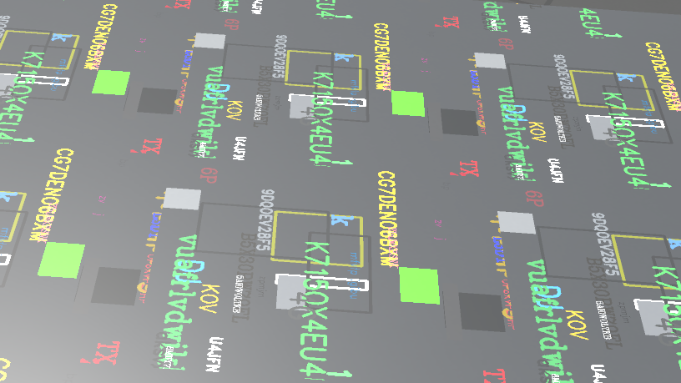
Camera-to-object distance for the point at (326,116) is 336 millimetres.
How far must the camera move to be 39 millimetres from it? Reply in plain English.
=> That would be 297 millimetres.
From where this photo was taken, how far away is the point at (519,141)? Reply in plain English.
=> Seen from the camera, the point at (519,141) lies at a depth of 334 millimetres.
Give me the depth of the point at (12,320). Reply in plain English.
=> The z-distance from the camera to the point at (12,320) is 267 millimetres.
